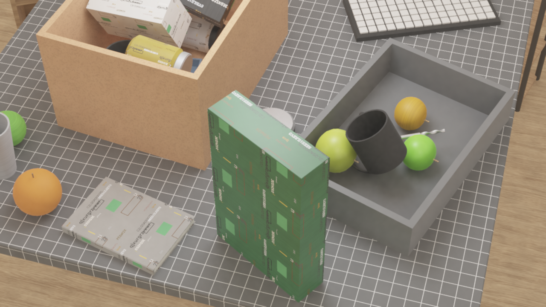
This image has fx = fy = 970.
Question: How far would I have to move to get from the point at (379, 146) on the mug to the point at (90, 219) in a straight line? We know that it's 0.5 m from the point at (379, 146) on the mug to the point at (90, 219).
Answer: 0.5 m

